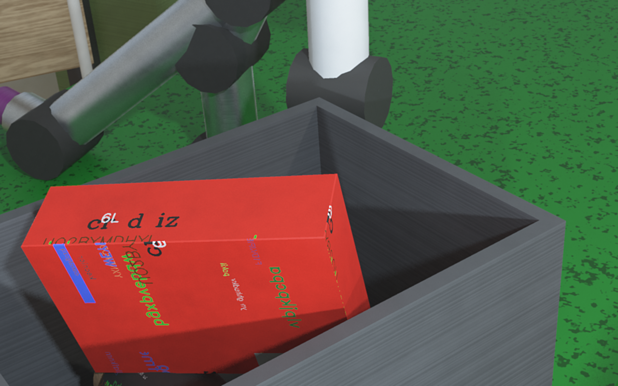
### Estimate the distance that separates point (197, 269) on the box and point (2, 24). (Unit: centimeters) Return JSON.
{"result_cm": 170.9}

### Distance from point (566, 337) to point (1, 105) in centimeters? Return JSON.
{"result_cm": 80.7}

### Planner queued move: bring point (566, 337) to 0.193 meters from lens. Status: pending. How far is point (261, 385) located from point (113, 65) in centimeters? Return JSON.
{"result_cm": 70.6}

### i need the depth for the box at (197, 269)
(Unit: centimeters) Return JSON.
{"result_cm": 62.7}

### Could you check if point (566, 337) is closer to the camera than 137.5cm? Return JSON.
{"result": true}

